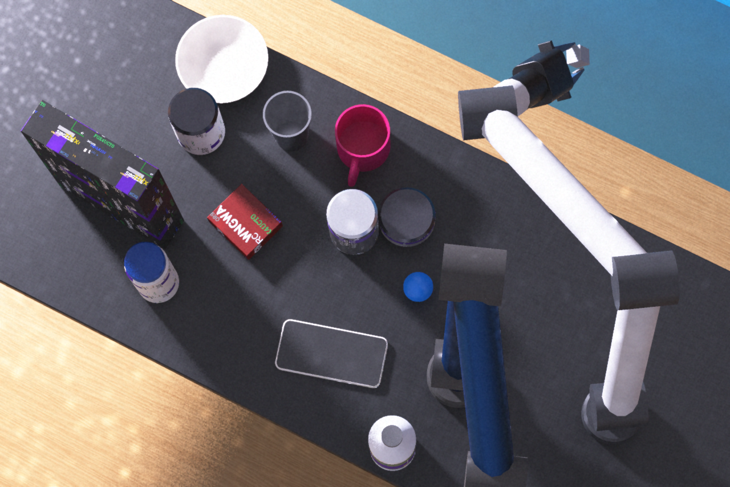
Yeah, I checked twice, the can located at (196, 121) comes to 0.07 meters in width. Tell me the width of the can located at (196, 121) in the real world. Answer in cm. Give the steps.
True size ≈ 7.0 cm, as given
There's nothing to calculate: the width is 7.0 cm.
